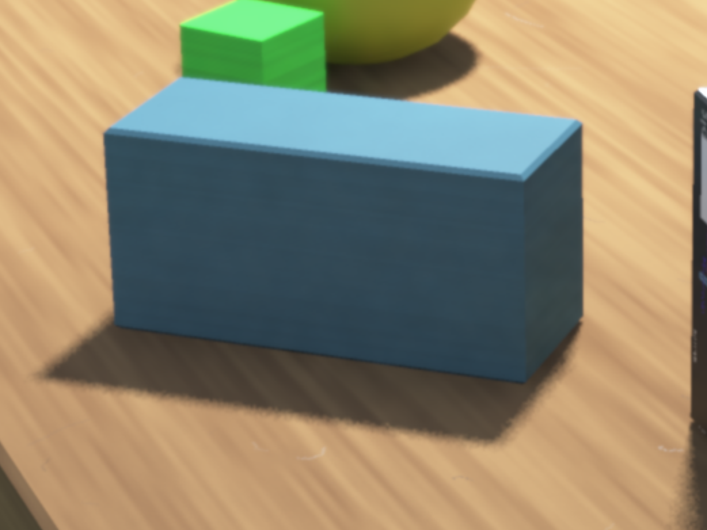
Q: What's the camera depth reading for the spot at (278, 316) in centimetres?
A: 69.3
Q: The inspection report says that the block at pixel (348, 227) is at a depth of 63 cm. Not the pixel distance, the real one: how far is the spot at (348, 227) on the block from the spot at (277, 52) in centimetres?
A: 14.2
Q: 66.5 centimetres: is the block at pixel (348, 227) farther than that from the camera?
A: No
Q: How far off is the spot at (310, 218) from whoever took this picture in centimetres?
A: 63.3
